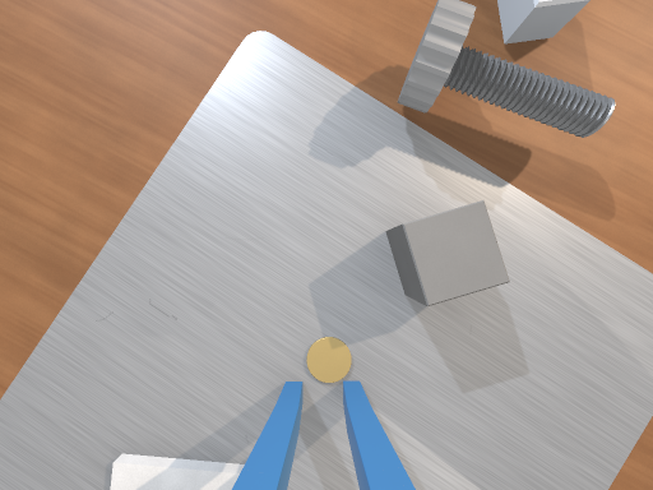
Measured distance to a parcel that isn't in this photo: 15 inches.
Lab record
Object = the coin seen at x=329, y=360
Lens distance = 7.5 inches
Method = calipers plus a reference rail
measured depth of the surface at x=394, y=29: 7.9 inches.
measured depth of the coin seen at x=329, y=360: 7.5 inches.
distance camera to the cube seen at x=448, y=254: 5.9 inches.
